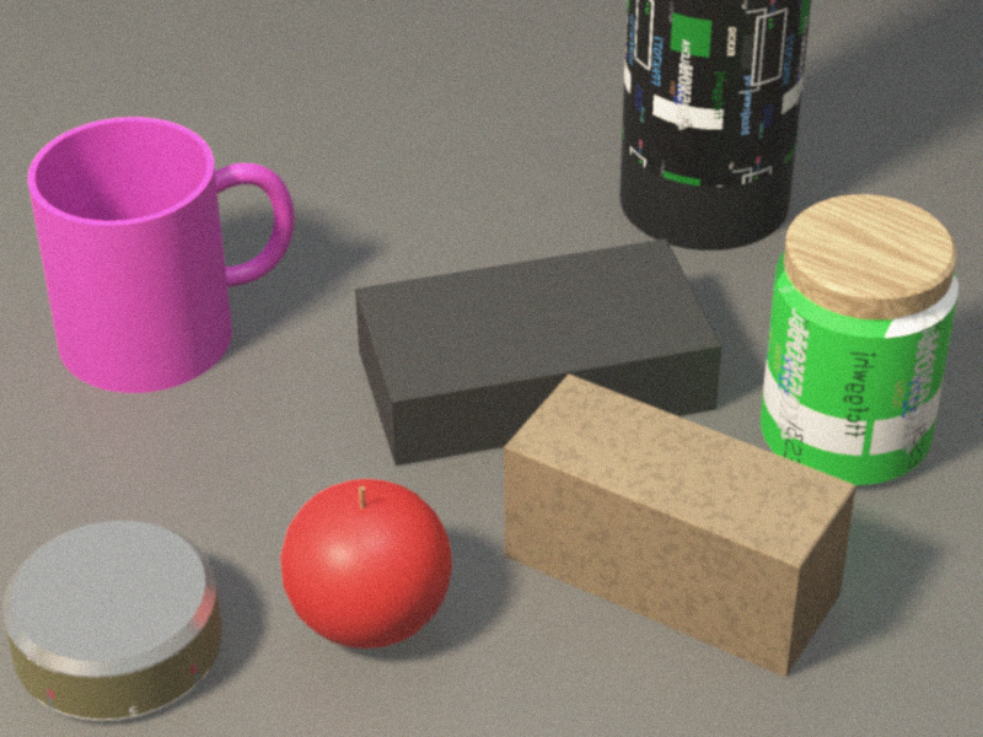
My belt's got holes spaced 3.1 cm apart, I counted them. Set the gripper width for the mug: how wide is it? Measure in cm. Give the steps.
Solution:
Distance ≈ 99.9 cm
Edge pixels: (45, 270), (294, 226)
Size in pixels = √((294 − 45)² + (270 − 226)²) = 253 px
Focal length ≈ 2160 px
Actual size = distance × size in pixels / focal length = 99.9 × 253 / 2160 = 11.7 cm
